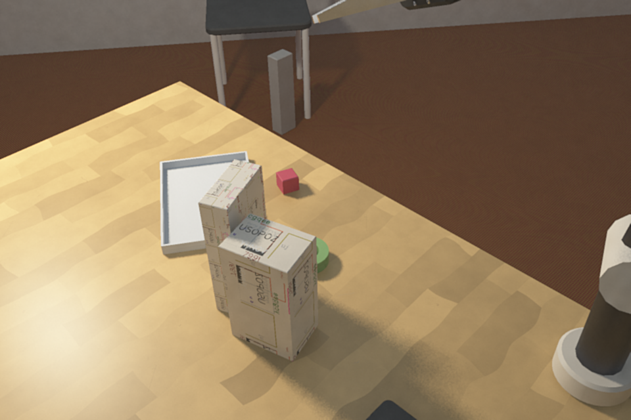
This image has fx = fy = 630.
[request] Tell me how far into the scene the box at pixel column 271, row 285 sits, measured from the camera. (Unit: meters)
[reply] 0.693 m
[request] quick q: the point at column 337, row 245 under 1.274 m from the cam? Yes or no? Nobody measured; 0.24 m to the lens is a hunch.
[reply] Yes
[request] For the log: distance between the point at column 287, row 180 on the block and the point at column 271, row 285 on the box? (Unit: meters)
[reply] 0.332 m
